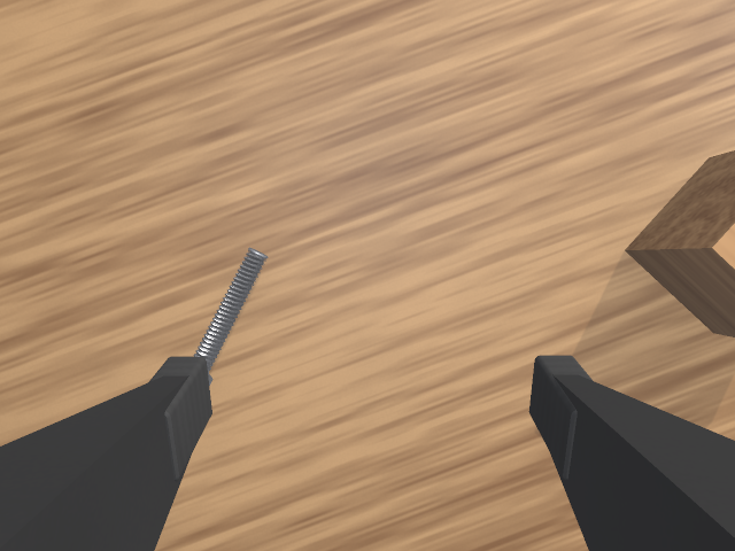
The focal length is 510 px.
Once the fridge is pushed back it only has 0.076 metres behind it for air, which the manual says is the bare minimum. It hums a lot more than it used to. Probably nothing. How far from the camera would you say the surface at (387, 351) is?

0.191 metres

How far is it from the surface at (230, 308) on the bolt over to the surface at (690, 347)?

0.174 metres

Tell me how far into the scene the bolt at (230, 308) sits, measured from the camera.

0.18 metres

